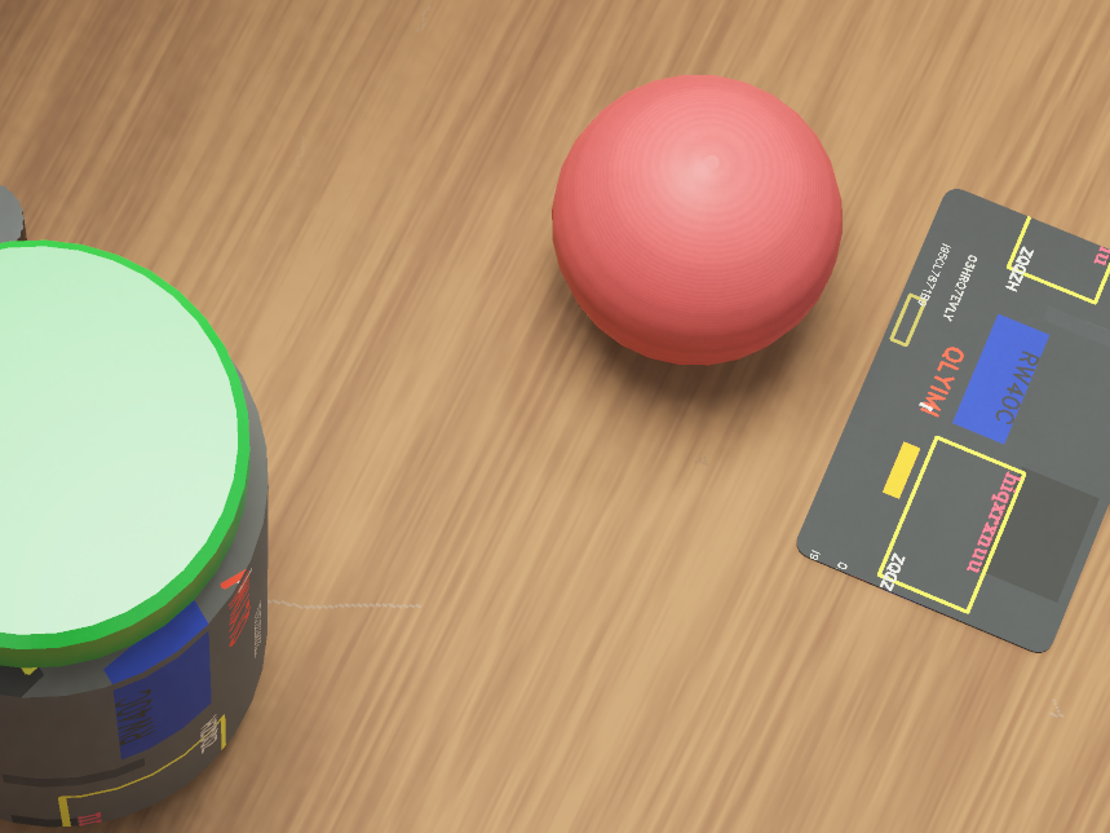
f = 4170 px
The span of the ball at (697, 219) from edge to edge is 0.056 m.
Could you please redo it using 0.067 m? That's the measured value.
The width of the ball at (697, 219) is 0.067 m.
